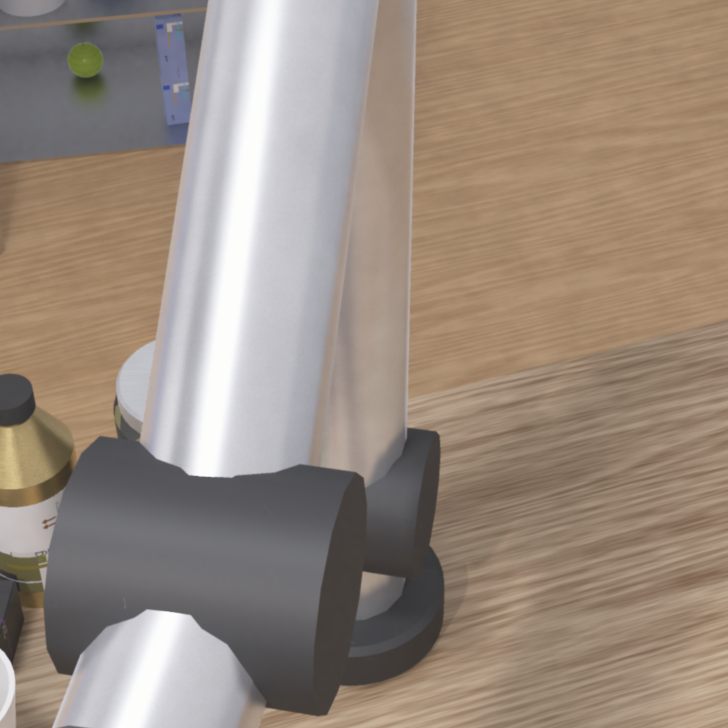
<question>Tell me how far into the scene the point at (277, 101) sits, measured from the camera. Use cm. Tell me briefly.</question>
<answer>63.9 cm.</answer>
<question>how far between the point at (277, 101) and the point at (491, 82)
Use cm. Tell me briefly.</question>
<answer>roughly 253.9 cm</answer>
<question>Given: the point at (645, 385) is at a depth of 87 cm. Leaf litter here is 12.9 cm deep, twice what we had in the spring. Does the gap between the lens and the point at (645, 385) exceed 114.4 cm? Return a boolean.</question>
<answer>False</answer>
